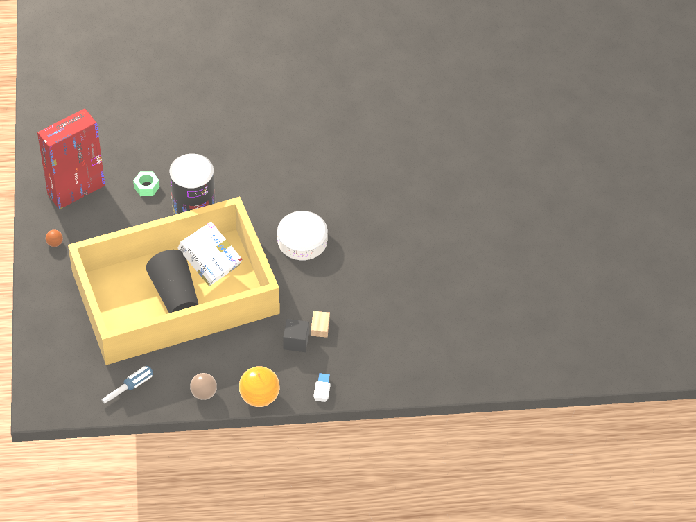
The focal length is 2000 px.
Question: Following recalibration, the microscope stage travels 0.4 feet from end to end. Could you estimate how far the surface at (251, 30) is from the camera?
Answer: Approximately 12.1 feet.

